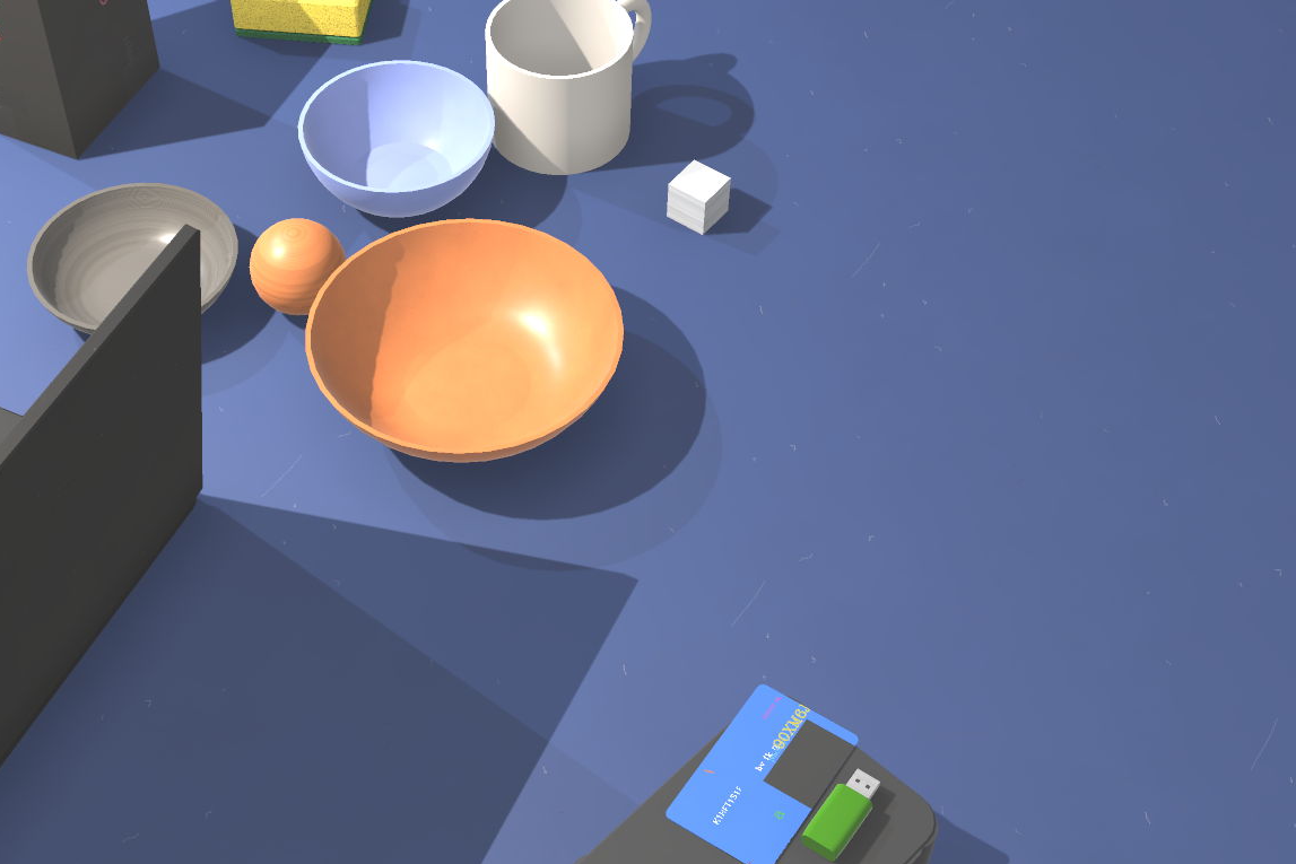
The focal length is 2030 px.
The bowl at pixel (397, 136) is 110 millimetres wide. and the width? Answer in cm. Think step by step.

True size = 11.0 cm (given)
There's nothing to calculate: the width is 11.0 cm.
